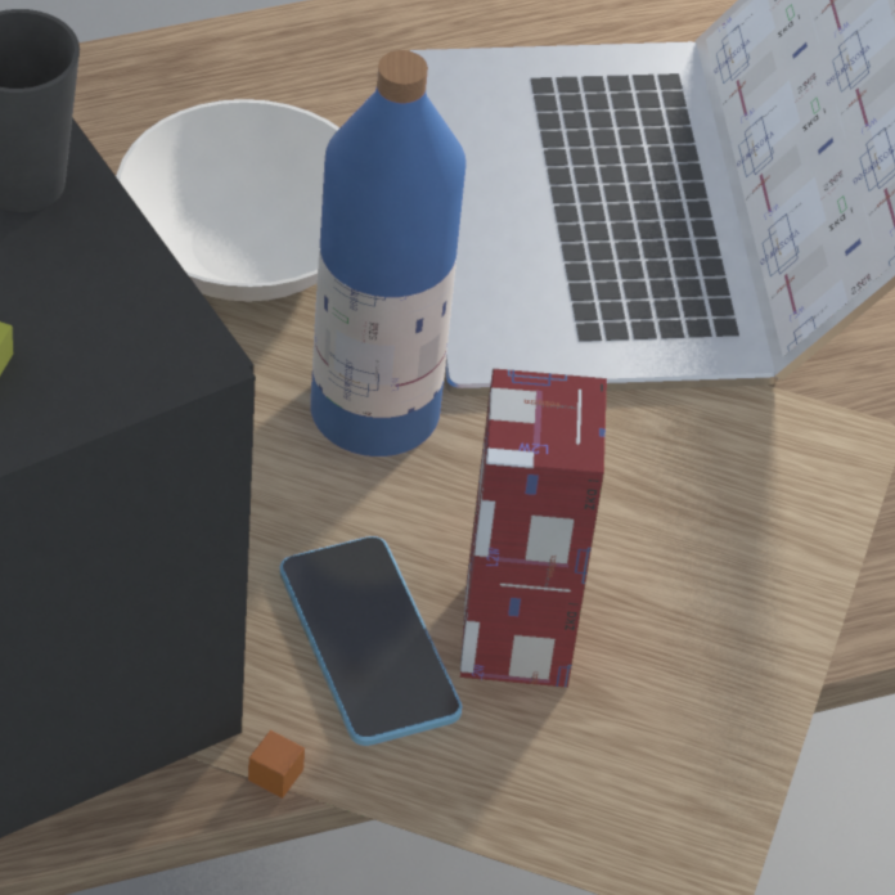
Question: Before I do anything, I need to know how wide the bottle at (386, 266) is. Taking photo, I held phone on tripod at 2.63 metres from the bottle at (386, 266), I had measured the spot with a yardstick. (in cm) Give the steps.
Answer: Depth = 263.0 cm (as stated)
Edge pixels: (319, 246), (455, 260)
Span in the image = √((455 − 319)² + (260 − 246)²) = 137 px
Focal length ≈ 3160 px
Actual span = depth × span in the image ÷ focal length = 263.0 × 137 ÷ 3160 = 11.4 cm
